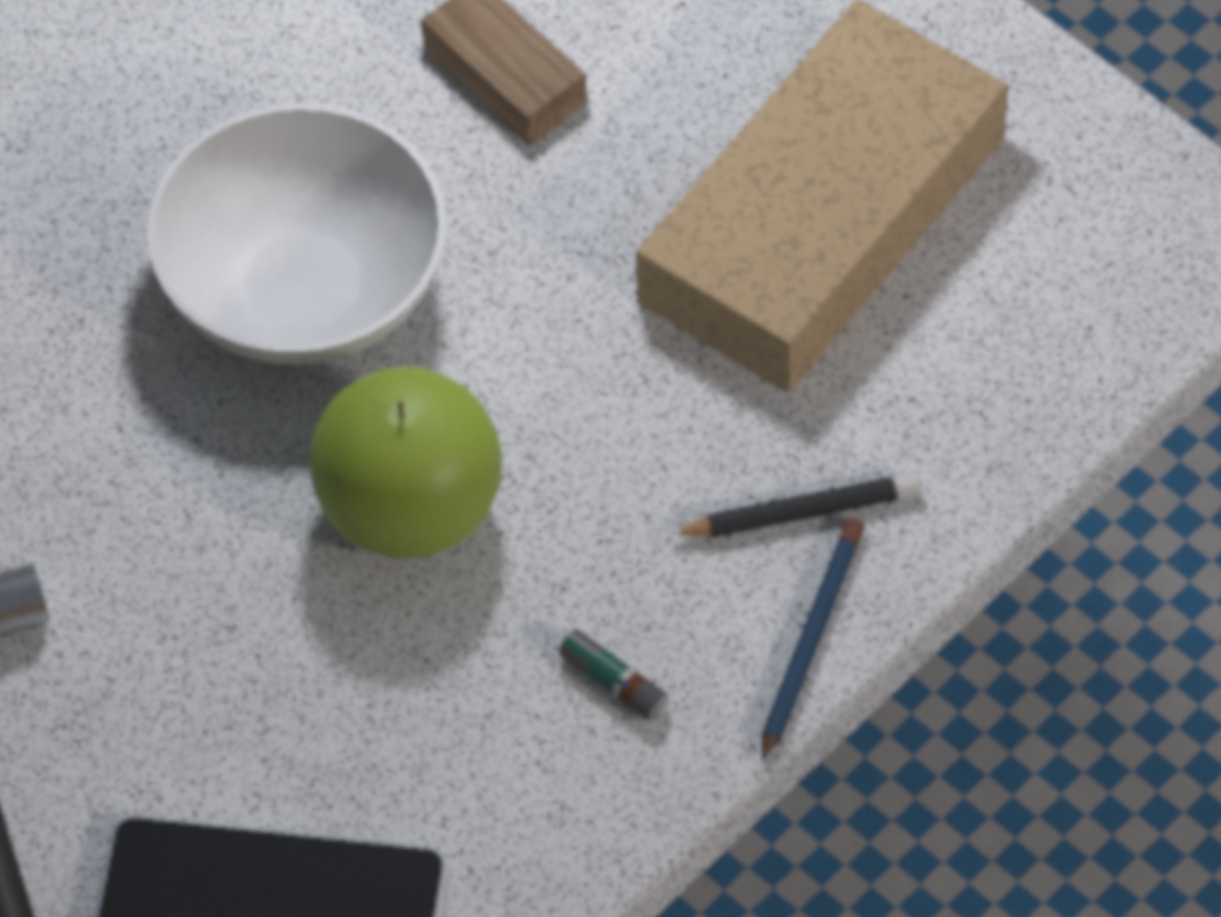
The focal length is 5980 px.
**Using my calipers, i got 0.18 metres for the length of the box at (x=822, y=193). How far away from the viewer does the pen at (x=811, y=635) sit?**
around 2.6 metres

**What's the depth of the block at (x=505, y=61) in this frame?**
around 2.73 metres

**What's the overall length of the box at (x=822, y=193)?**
0.18 metres

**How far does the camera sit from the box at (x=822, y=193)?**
around 2.67 metres

